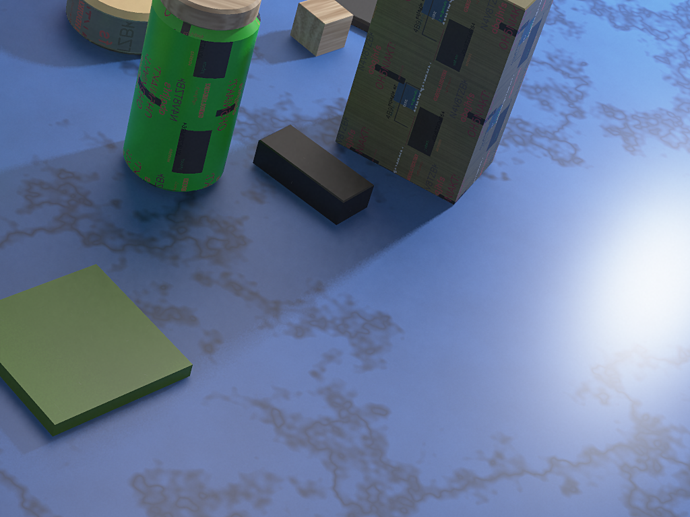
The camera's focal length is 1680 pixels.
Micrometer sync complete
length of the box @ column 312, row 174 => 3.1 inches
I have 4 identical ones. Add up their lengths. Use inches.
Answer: 12.4 inches.
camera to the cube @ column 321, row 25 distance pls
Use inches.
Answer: 47.1 inches.
